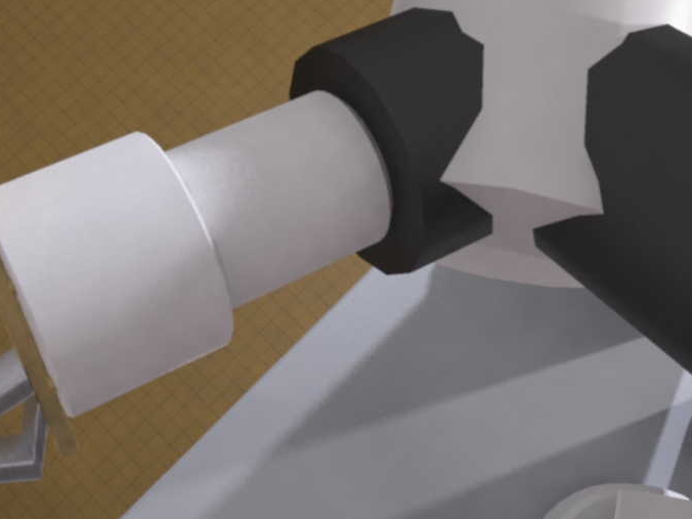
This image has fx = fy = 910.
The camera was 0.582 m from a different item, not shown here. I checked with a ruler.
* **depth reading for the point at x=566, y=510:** 0.584 m
